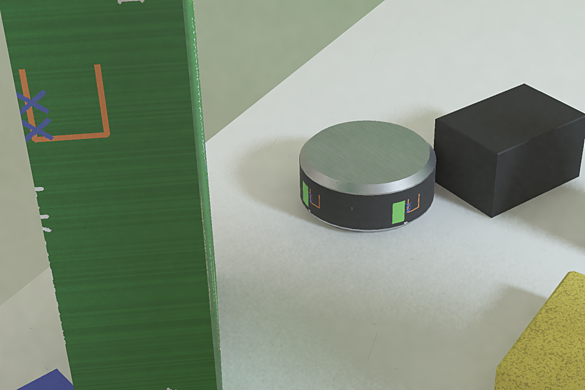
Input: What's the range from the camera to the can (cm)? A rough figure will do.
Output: It's roughly 61 centimetres from the lens.
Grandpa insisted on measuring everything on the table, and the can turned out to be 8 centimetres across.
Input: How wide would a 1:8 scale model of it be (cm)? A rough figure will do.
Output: Going by the figure you gave, it's 1 centimetre.
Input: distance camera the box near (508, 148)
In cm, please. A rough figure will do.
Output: That's 60 centimetres.
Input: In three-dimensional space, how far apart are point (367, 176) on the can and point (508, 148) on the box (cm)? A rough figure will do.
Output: 8 centimetres
